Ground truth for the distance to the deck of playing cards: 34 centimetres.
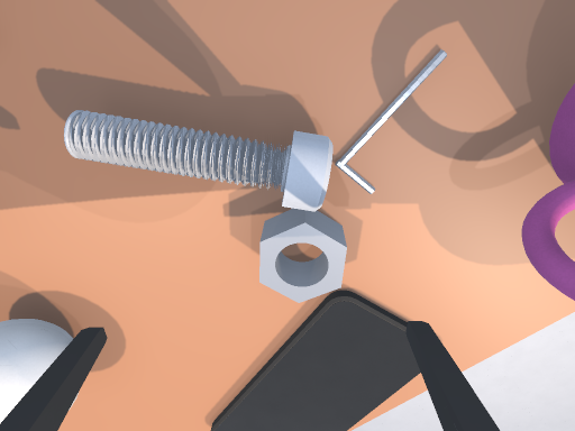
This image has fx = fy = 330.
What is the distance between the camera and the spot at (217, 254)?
Along the camera's viewing axis, the spot at (217, 254) is 17.5 centimetres out.
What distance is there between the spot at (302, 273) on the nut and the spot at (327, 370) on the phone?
Measured in 3D, the distance from the spot at (302, 273) on the nut to the spot at (327, 370) on the phone is 7.5 centimetres.
